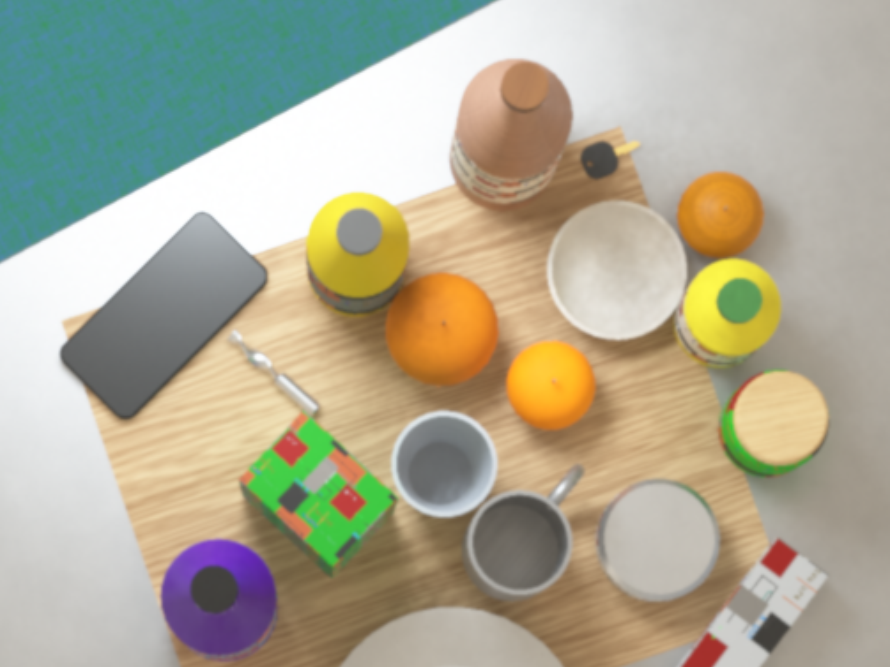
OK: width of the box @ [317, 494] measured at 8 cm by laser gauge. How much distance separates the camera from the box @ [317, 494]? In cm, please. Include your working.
Physical size = 8.0 cm (your figure)
Edges: (268, 448), (367, 540)
Apparent size = sqrt((367 - 268)**2 + (540 - 448)**2) = 135 px
Focal length ~ 3960 px
Distance from the camera = focal length * physical size / apparent size = 3960 * 8.0 / 135 = 234.7 cm
